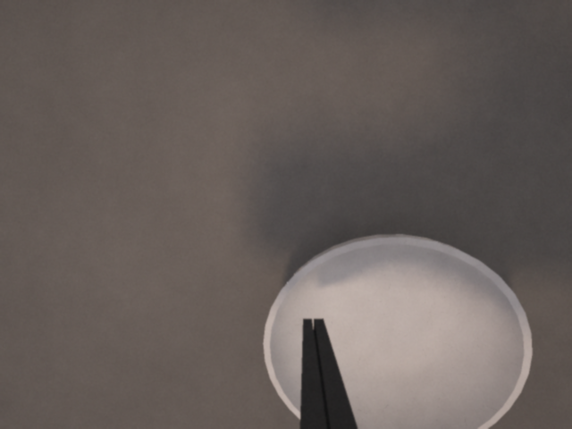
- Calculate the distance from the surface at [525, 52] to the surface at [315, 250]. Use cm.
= 12.5
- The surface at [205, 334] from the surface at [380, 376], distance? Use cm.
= 10.4
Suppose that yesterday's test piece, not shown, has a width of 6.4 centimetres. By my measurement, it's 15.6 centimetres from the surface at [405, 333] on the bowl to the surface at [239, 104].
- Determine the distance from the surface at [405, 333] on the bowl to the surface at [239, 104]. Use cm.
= 15.6
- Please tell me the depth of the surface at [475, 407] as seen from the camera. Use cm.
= 16
